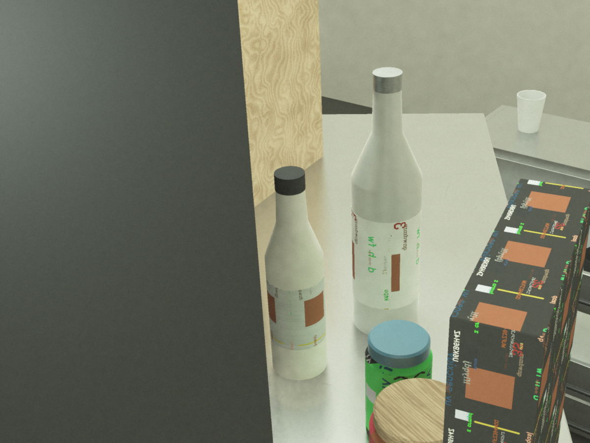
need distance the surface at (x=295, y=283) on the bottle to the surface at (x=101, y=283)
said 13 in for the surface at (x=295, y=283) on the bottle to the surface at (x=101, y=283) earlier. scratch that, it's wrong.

14.3 in.

